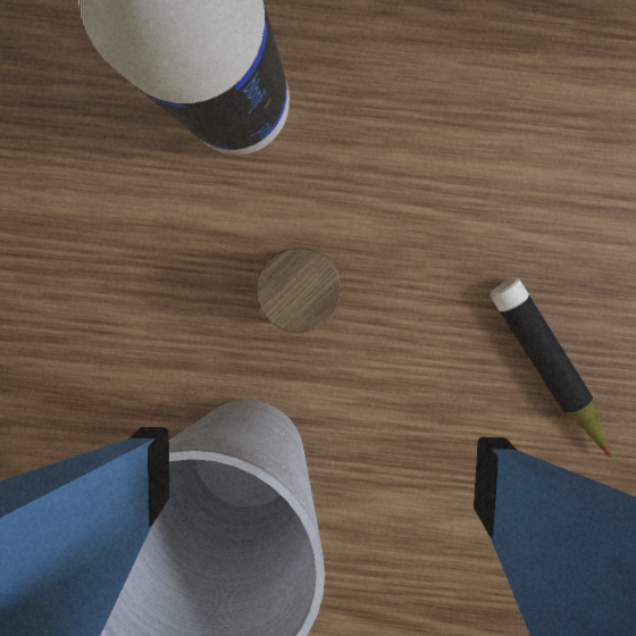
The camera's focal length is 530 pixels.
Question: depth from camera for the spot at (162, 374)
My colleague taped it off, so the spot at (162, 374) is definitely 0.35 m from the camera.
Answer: 0.35 m.

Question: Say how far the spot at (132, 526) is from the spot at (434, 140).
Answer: 0.277 m.

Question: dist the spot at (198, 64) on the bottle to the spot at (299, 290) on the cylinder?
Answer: 0.124 m.

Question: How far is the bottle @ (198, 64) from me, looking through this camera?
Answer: 0.187 m.

